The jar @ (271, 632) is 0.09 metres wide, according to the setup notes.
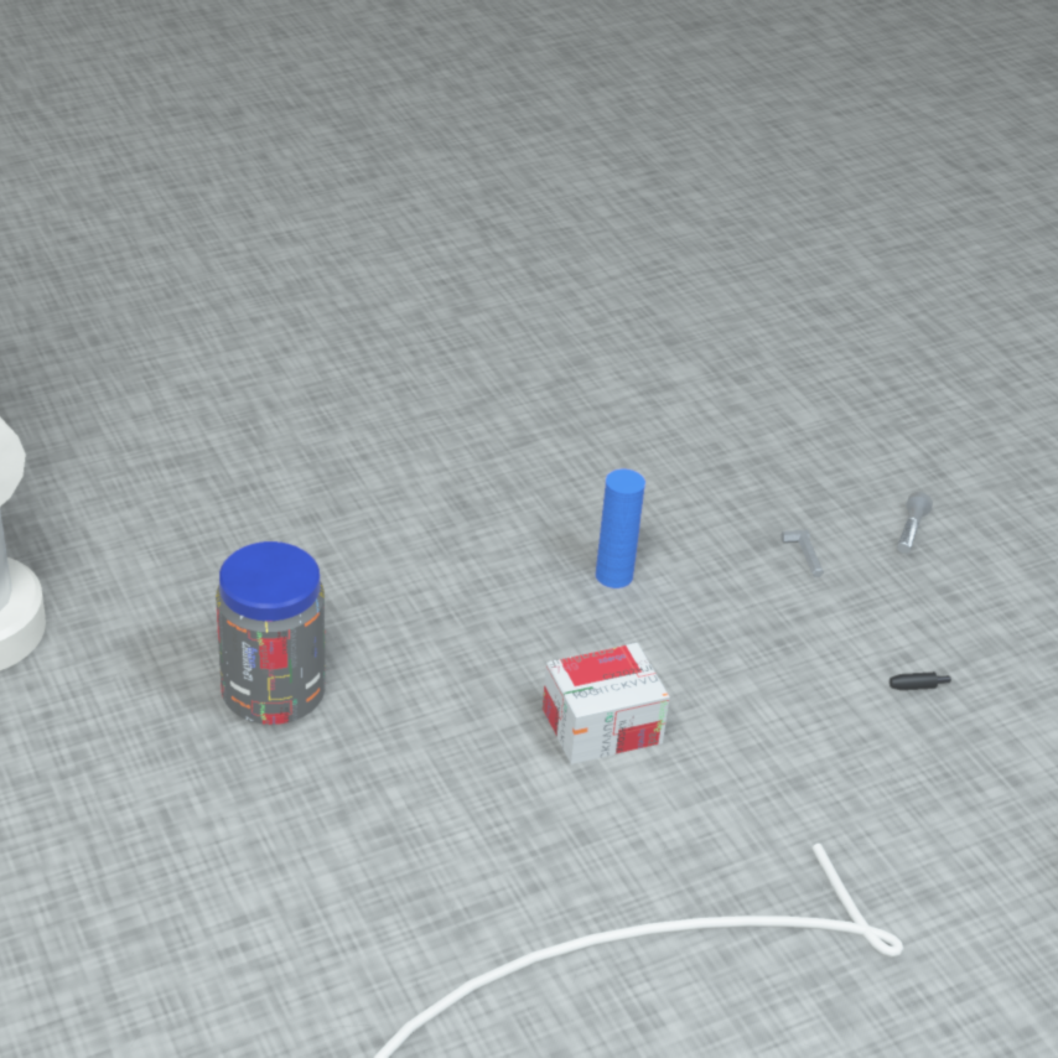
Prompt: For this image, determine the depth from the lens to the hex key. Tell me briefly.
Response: The camera is 1.9 metres from the hex key.

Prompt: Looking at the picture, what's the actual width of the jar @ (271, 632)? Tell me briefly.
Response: 0.09 metres

